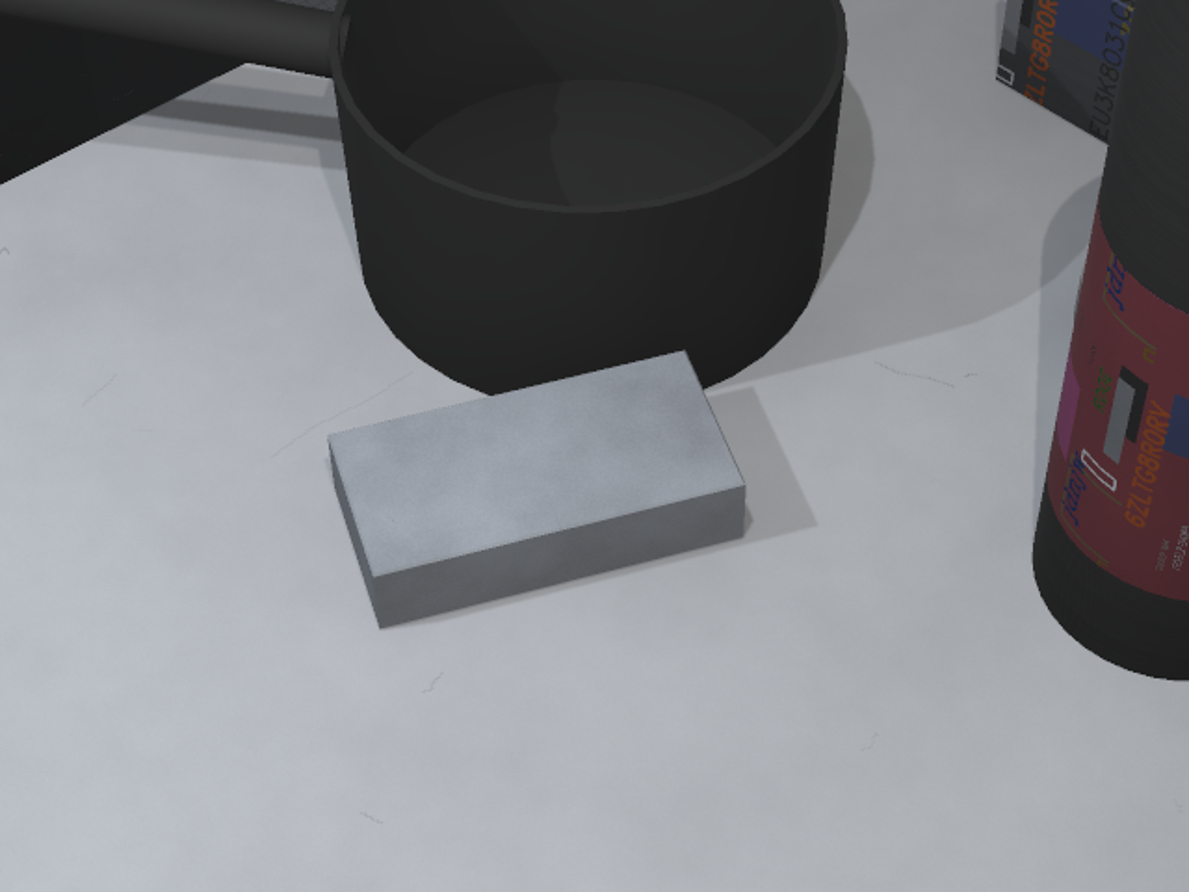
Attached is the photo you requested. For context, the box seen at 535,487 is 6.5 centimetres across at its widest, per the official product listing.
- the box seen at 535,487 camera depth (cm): 82
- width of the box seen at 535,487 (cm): 6.5
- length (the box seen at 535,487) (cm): 12.3
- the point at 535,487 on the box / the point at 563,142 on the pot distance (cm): 18.7
